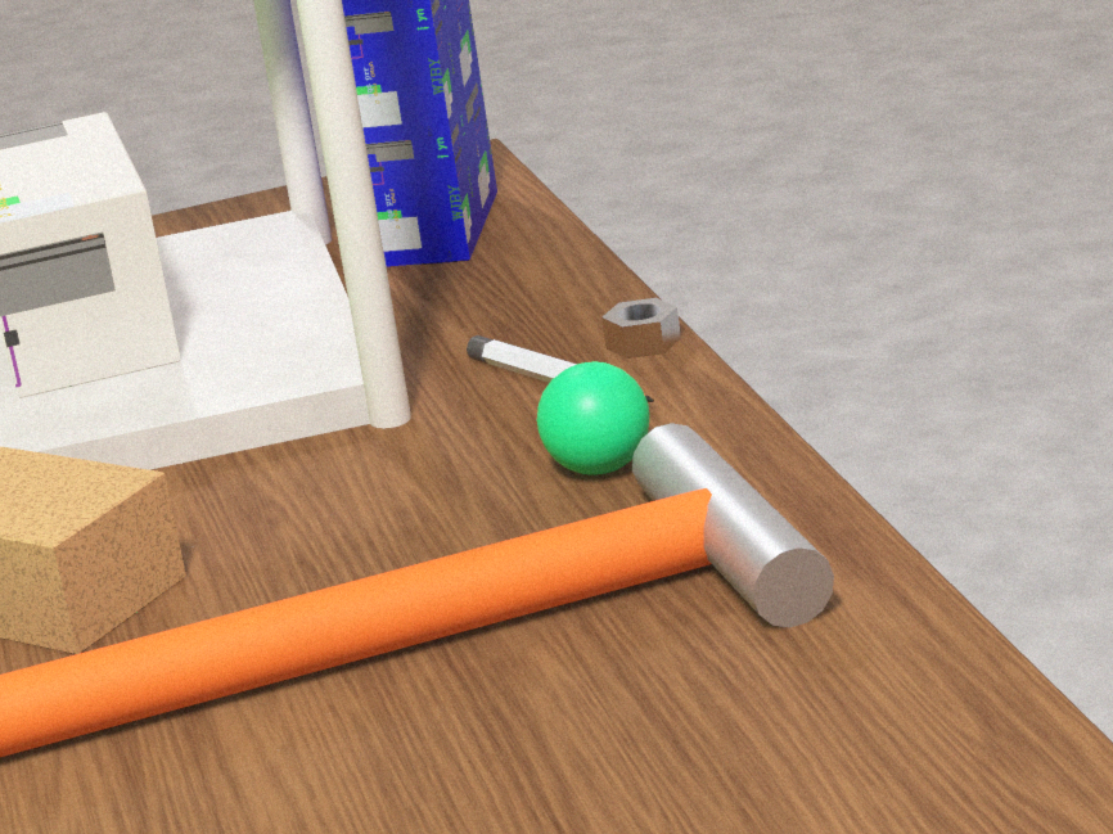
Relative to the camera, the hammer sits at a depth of 860 mm.
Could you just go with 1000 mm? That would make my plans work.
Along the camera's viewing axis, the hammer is 860 mm out.
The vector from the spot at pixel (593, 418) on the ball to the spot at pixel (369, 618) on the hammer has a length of 134 mm.
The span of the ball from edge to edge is 39 mm.
